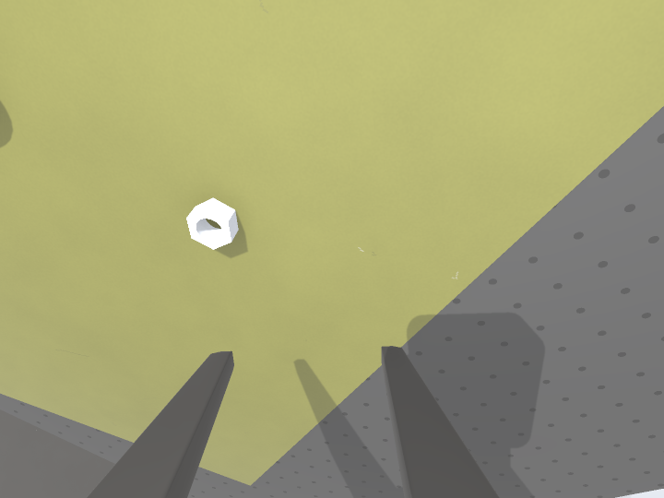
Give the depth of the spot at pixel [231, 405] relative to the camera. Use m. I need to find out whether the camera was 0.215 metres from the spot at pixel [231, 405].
0.198
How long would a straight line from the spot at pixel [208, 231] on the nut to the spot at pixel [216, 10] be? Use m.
0.062
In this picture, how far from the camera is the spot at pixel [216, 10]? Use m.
0.093
